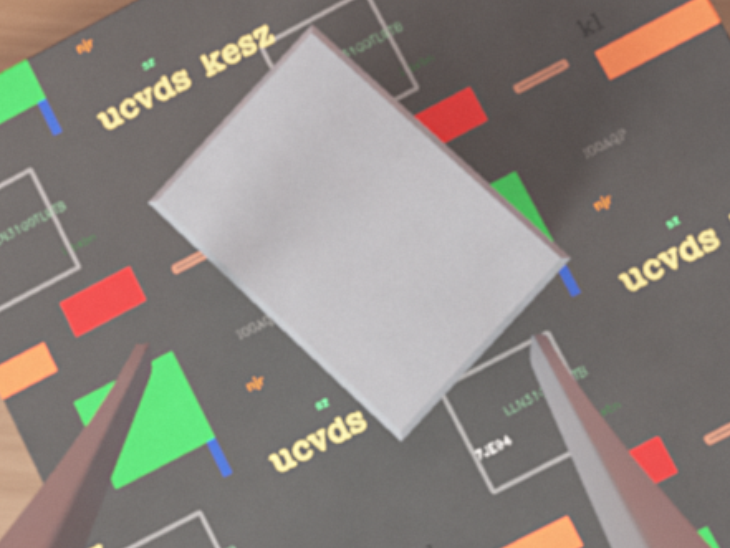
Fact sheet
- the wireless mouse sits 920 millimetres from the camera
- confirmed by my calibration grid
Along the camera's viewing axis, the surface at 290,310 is 165 millimetres out.
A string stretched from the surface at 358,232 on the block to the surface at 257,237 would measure 18 millimetres.
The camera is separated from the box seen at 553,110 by 211 millimetres.
